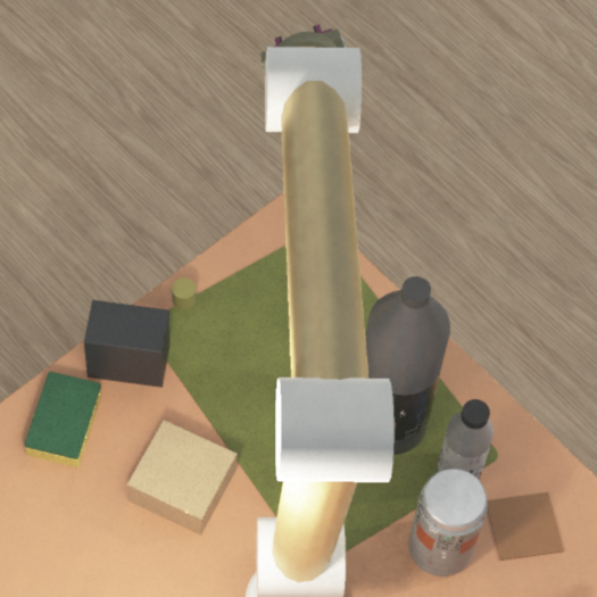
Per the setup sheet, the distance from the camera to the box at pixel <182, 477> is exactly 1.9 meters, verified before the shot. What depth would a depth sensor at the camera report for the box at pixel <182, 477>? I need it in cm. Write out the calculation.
Depth = 190.0 cm (your figure)
There's nothing to calculate: the depth is 190.0 cm.
